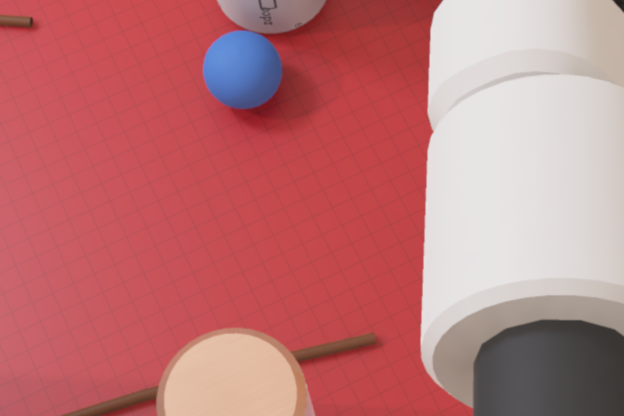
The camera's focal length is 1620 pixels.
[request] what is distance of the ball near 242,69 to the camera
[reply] 864mm
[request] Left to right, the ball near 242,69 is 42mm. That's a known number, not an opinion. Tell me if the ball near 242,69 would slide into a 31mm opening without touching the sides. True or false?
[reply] False
